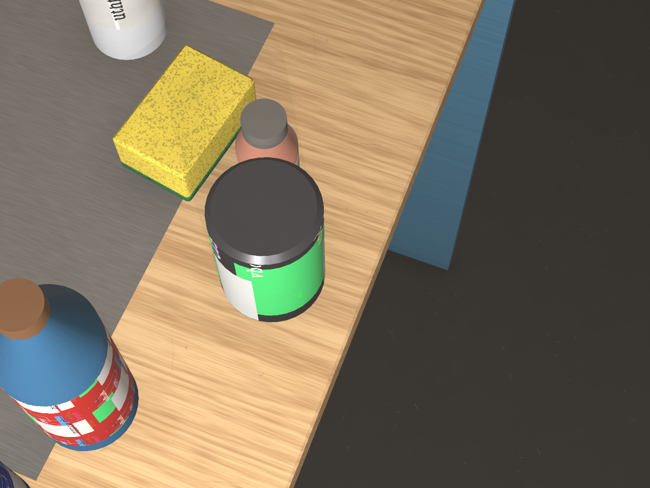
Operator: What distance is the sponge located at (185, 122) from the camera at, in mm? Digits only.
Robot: 778
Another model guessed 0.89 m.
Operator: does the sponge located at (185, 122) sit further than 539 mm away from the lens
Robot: yes
